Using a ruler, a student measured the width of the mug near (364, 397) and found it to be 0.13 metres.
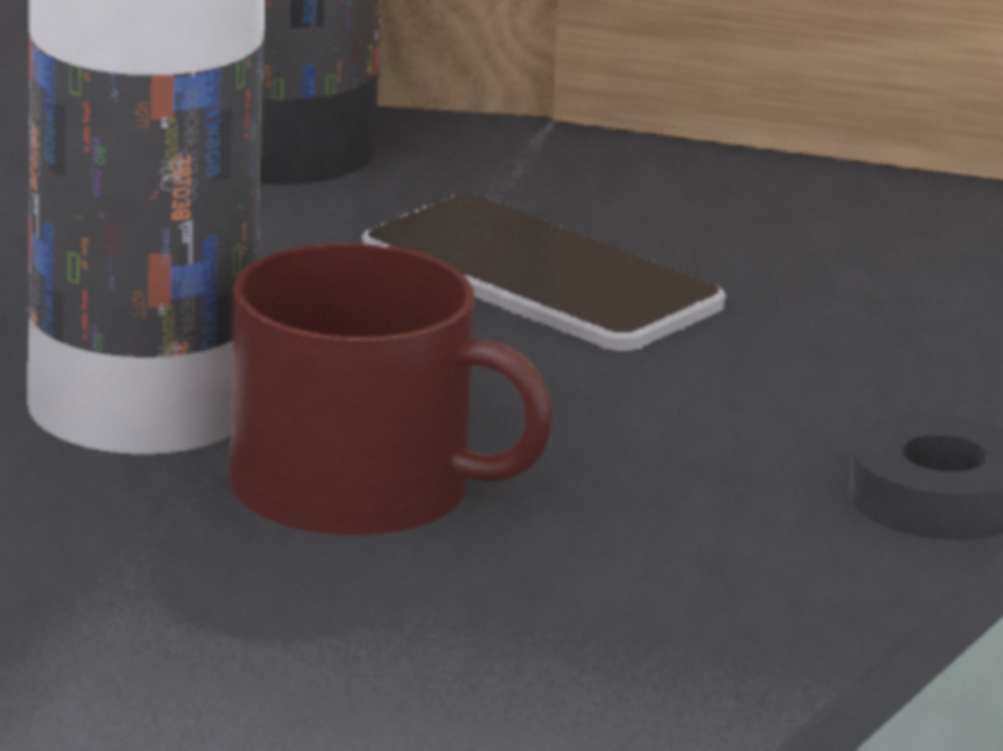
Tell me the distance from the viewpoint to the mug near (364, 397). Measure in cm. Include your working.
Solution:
True size = 13.0 cm (your figure)
Edge pixels: (231, 386), (547, 393)
Size in the image = √((547 - 231)² + (393 - 386)²) = 316 px
Focal length ≈ 4880 px
Distance from the camera = focal length × true size / size in the image = 4880 × 13.0 / 316 = 200.8 cm
